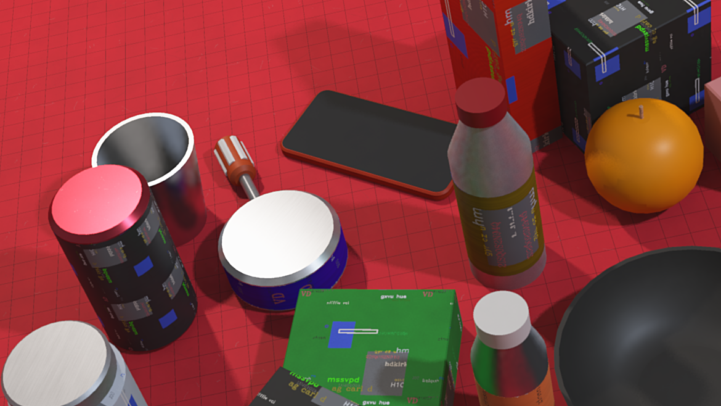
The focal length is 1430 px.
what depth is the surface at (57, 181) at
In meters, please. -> 1.09 m.
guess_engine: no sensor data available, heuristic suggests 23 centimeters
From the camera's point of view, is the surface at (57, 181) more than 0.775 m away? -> Yes.
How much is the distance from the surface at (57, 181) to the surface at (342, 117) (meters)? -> 0.224 m.
